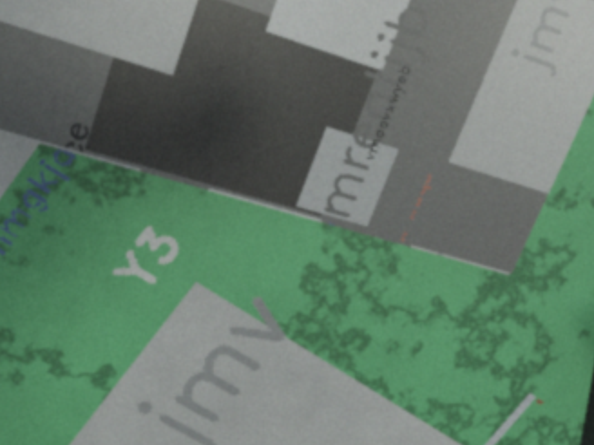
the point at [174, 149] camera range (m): 0.214
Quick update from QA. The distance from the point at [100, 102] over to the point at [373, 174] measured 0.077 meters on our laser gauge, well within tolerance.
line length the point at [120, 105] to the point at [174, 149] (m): 0.018
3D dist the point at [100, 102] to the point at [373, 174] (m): 0.077
